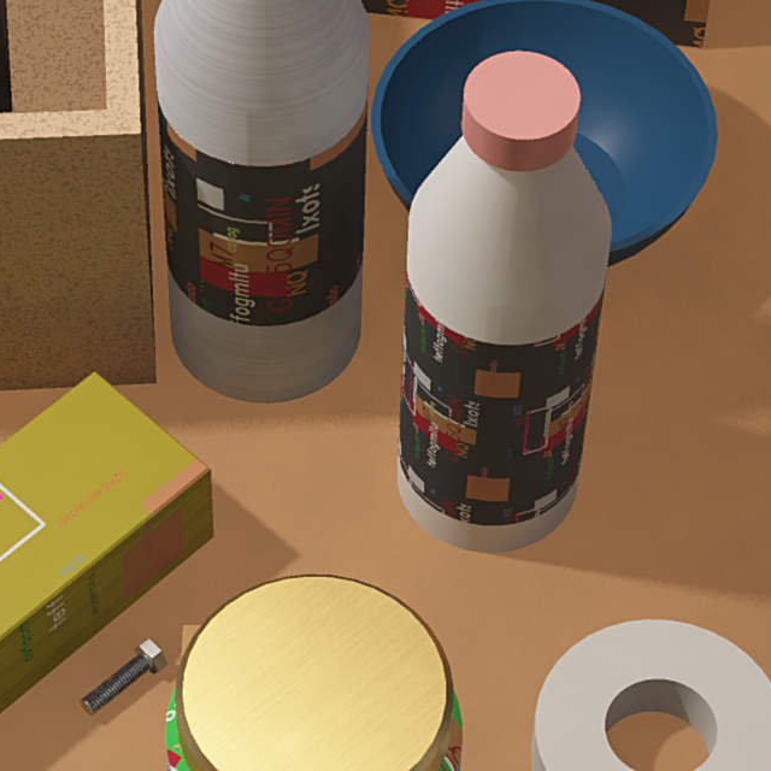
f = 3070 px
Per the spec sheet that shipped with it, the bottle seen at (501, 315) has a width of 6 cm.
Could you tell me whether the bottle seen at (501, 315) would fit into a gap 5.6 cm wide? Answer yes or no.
No
